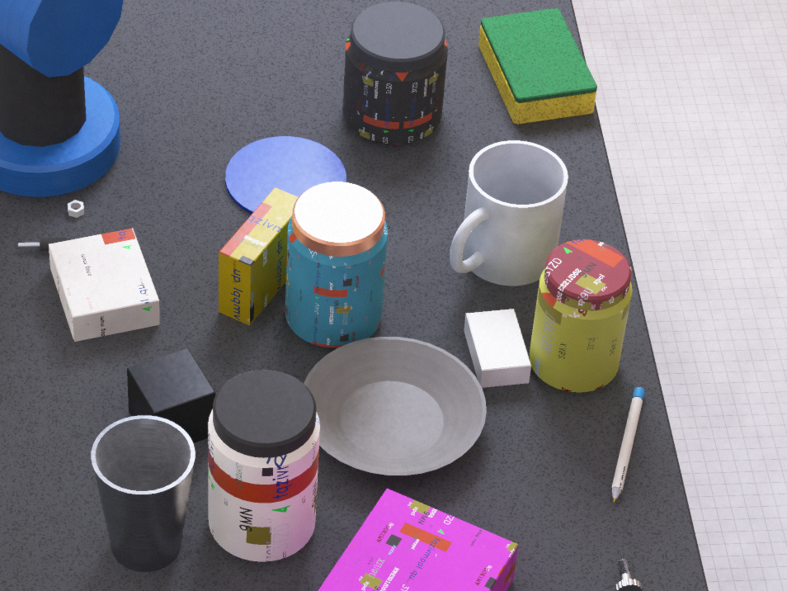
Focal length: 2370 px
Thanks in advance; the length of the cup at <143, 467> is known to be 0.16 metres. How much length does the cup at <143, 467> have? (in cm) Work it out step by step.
True size ≈ 16.0 cm (your figure)
No estimate is needed, so the answer is 16.0 cm.
